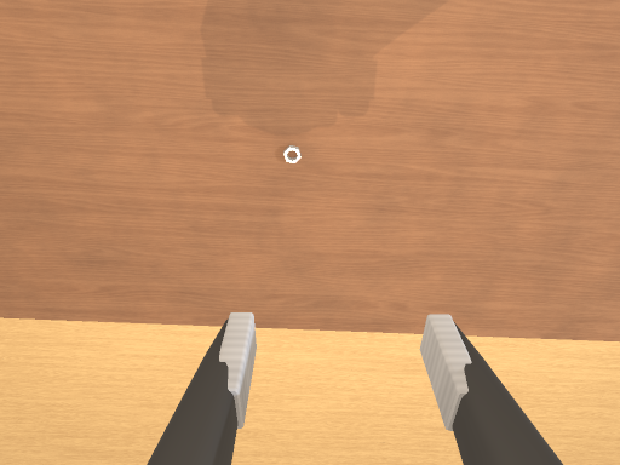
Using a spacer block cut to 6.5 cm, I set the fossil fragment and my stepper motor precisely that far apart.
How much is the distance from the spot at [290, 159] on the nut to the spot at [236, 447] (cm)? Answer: 188.2 cm
